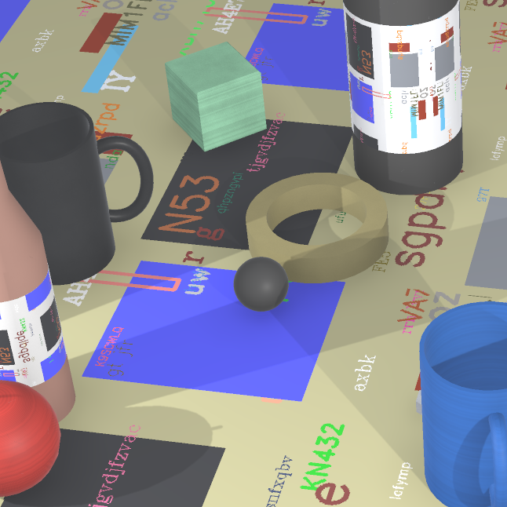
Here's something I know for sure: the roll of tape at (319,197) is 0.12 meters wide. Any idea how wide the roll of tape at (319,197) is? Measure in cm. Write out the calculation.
True size = 12.0 cm, as given
Answer: 12.0 cm
